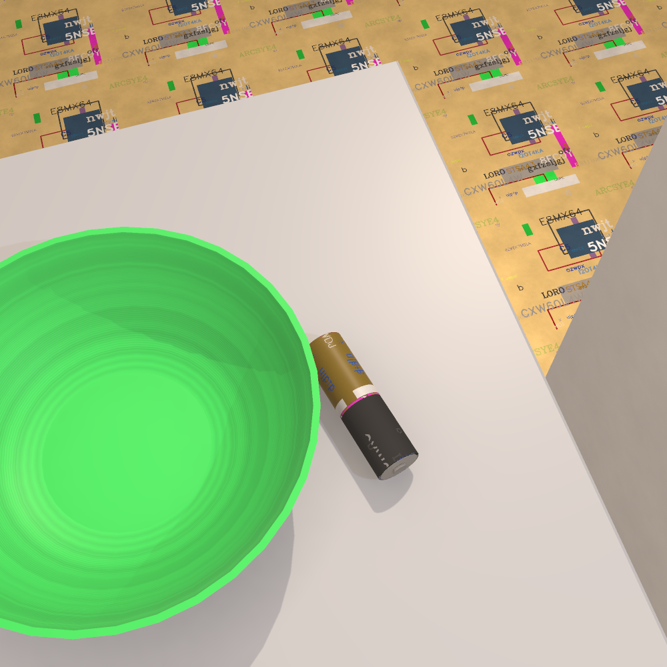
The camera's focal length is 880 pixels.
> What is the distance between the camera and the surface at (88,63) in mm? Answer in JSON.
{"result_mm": 1756}
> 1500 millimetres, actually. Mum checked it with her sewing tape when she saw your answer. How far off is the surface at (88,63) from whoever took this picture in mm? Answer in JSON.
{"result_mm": 1500}
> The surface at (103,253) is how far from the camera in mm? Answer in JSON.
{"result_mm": 347}
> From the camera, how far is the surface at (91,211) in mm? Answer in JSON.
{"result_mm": 401}
